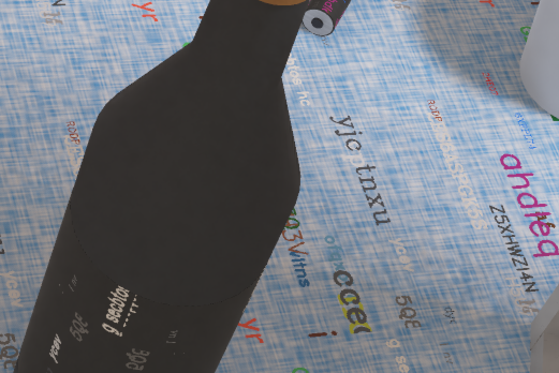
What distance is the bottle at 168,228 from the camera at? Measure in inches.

25.7

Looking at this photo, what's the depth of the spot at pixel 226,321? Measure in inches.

27.9

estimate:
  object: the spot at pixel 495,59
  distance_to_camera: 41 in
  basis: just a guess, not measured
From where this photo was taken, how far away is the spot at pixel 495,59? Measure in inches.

40.2

